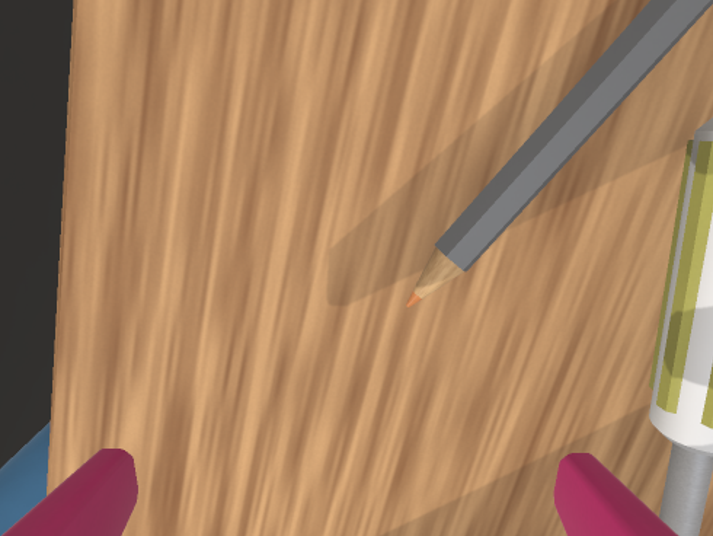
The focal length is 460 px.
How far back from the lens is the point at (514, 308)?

119 millimeters

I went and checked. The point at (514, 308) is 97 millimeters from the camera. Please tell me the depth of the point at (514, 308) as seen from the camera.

97 millimeters

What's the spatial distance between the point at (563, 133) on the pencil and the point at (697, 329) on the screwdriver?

44 millimeters

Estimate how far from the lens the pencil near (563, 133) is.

80 millimeters

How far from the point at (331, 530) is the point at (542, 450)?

54 millimeters

